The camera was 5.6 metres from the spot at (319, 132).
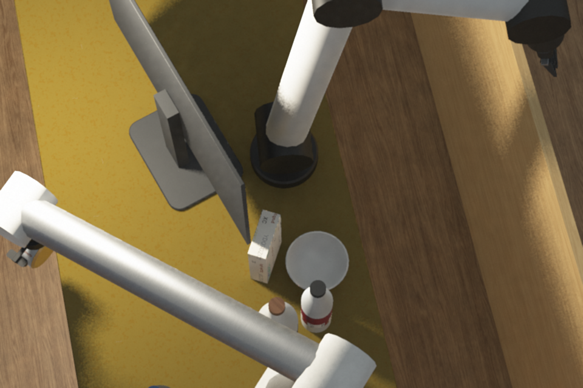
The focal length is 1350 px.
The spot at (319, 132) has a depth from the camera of 5.6 metres.
